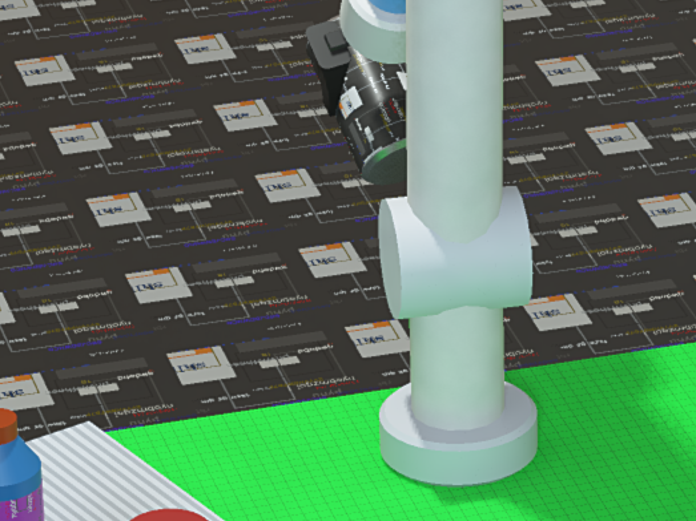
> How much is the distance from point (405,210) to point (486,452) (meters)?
0.19m
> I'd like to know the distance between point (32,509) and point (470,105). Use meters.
0.41m
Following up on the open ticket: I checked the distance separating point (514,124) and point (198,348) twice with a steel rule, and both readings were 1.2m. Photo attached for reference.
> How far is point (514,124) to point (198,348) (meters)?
1.2m
